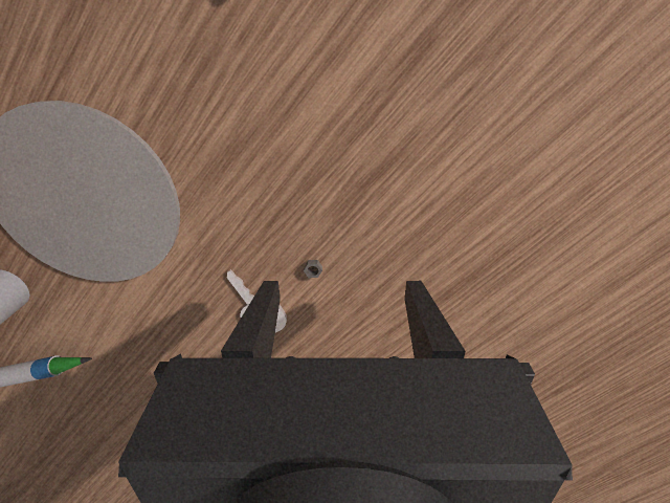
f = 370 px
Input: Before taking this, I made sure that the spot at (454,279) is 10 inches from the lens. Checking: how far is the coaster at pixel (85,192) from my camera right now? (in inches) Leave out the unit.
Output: 8.6
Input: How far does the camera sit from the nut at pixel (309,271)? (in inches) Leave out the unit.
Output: 9.8
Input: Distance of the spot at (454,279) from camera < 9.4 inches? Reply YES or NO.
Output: NO
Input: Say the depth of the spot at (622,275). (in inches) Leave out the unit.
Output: 9.9
